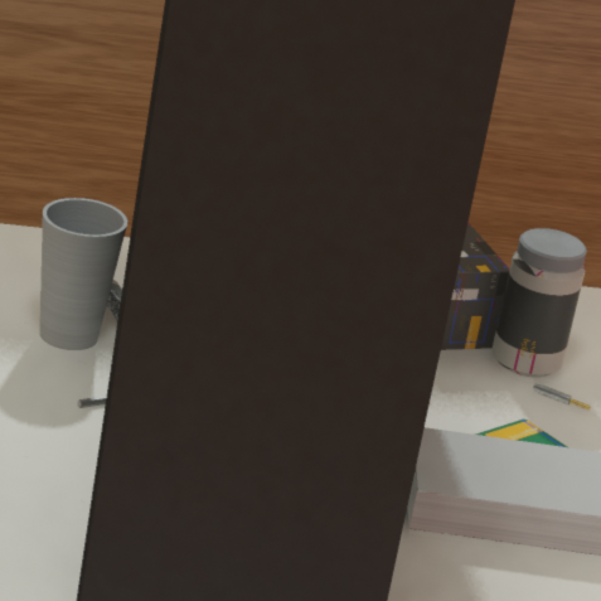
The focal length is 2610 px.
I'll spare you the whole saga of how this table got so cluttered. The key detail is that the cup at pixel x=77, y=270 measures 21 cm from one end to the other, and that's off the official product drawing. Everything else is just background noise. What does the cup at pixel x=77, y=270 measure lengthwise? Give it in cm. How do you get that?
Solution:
True span: about 21.0 cm (your figure)
No estimate is needed, so the answer is 21.0 cm.
